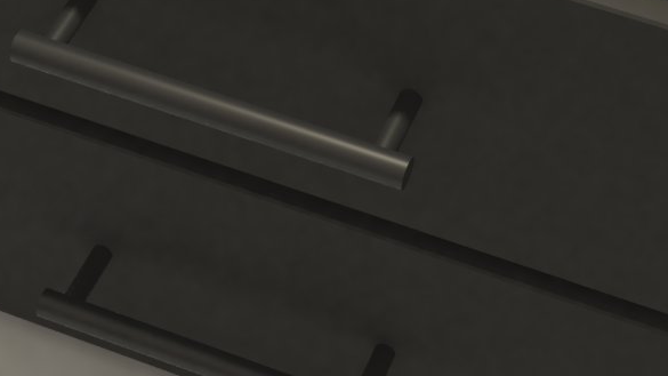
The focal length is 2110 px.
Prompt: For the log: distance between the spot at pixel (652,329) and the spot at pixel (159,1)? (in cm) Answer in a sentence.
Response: It comes to 19.7 cm.

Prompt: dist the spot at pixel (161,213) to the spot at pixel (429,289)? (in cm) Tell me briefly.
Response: 10.3 cm

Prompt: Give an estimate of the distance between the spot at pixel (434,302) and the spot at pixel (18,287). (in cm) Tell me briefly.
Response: Around 18.7 cm.

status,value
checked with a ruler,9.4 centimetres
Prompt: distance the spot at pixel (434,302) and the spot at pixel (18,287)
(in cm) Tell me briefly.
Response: 9.4 cm, going by the figure you gave.

